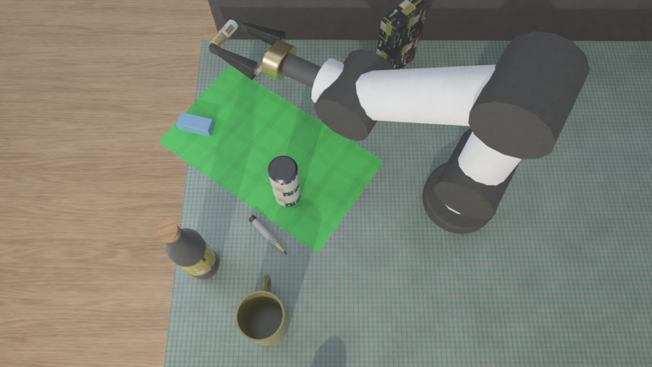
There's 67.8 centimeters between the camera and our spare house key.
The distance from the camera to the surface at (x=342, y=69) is 83.8 centimeters.
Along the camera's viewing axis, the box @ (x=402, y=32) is 94 centimeters out.
